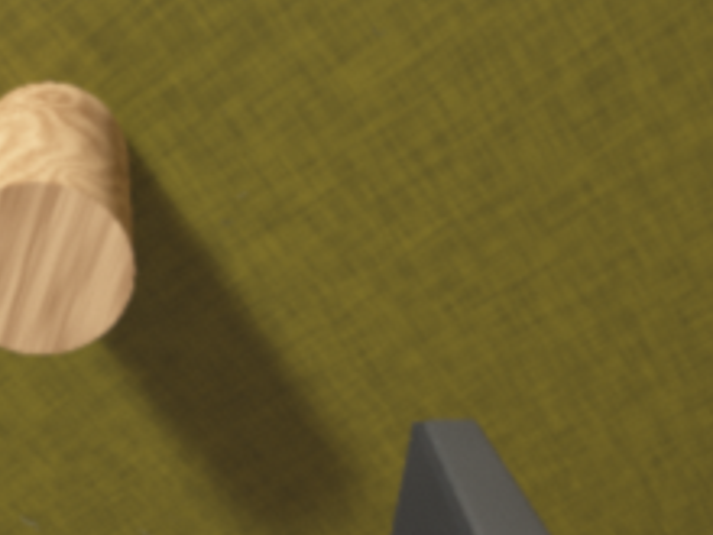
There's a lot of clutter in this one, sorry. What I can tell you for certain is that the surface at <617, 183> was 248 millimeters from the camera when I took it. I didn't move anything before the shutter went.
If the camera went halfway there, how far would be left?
124 millimeters.

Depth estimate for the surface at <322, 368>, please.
254 millimeters.

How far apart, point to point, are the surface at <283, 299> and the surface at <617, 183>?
76 millimeters.

